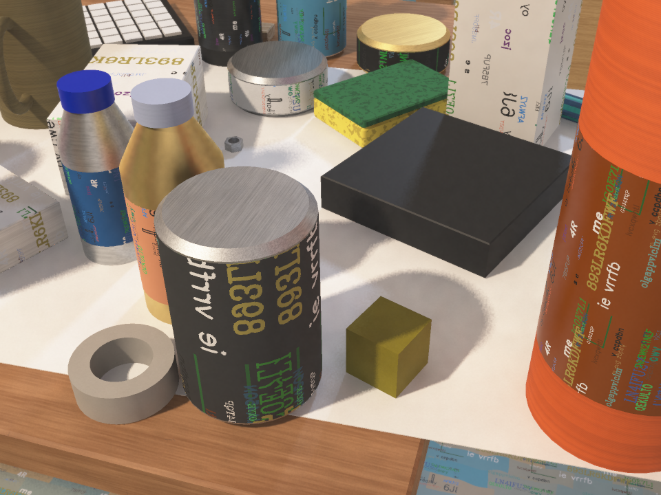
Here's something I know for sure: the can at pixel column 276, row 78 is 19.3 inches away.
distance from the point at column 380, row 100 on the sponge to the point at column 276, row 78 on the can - 2.6 inches
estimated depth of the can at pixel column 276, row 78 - 19.3 inches
